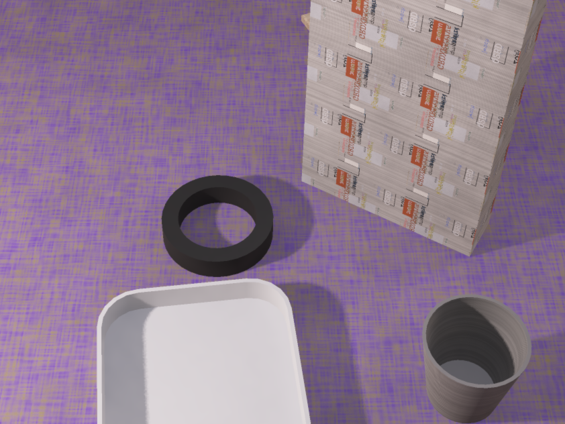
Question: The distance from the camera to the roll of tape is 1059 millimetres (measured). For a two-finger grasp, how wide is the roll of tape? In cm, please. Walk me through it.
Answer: Distance from the camera ~ 105.9 cm (as stated)
Edges: (162, 226), (272, 226)
Size in the image = 272 - 162 = 110 px
Focal length ~ 1010 px
True size = distance from the camera * size in the image / focal length = 105.9 * 110 / 1010 = 11.5 cm
